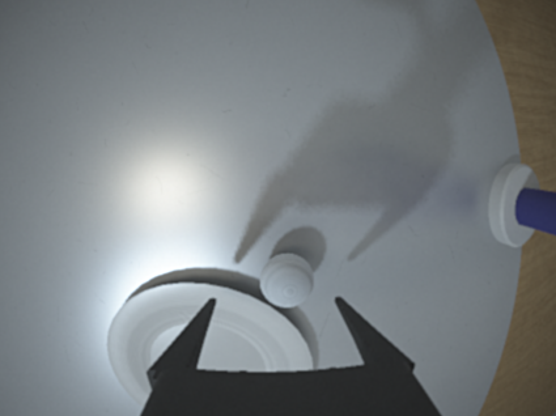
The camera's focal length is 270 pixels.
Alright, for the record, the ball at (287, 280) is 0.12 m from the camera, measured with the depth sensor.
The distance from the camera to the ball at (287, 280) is 0.12 m.
